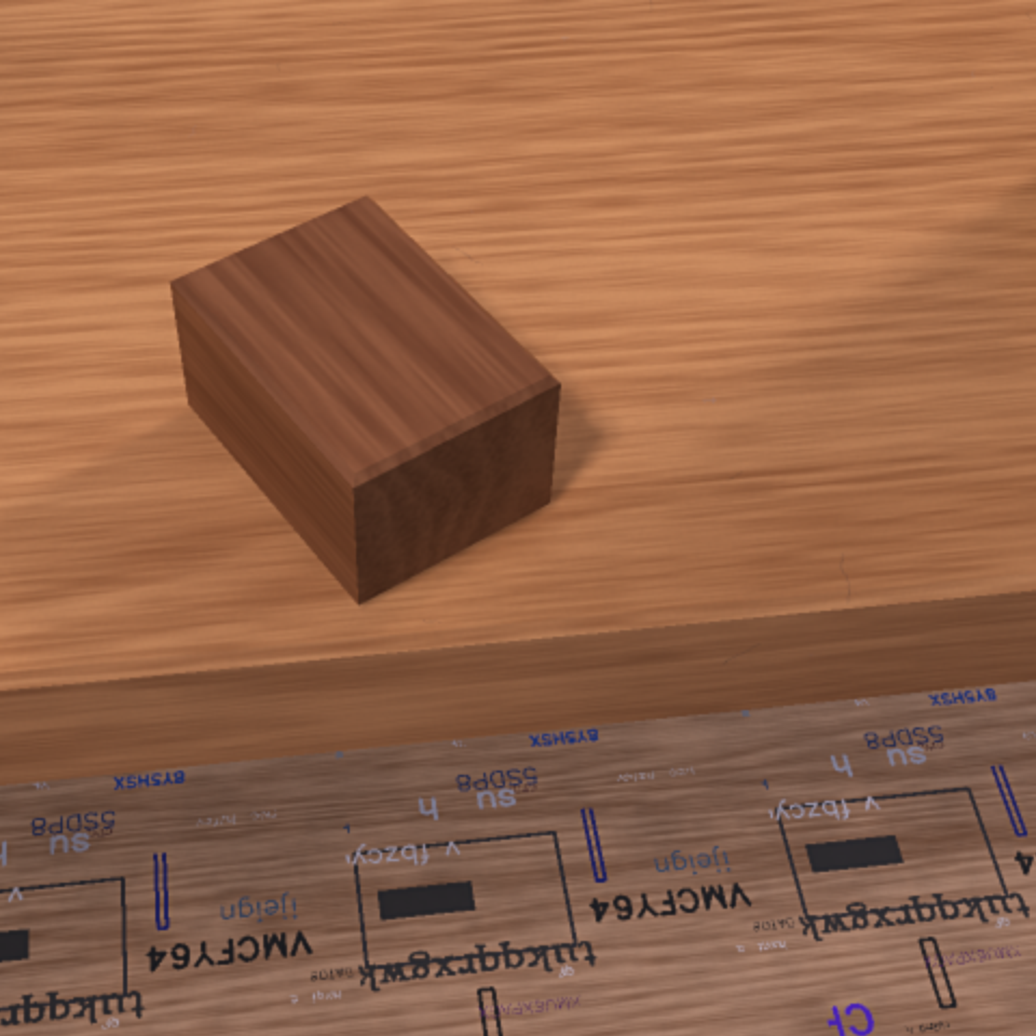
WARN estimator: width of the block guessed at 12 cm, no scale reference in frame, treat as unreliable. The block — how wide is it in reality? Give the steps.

Distance from the camera ≈ 27.7 cm
Endpoints: (249, 246), (490, 531)
Span in pixels = √((490 - 249)² + (531 - 246)²) = 373 px
Focal length ≈ 1760 px
Real span = distance from the camera × span in pixels / focal length = 27.7 × 373 / 1760 = 5.9 cm
